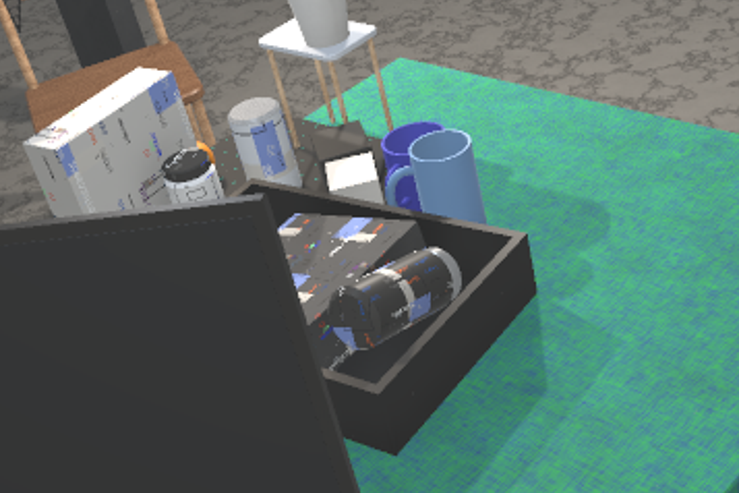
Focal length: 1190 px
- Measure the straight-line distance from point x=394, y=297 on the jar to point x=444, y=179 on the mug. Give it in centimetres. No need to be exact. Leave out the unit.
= 23
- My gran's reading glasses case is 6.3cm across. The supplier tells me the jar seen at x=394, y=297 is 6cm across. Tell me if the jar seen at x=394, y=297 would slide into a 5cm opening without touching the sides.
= No.
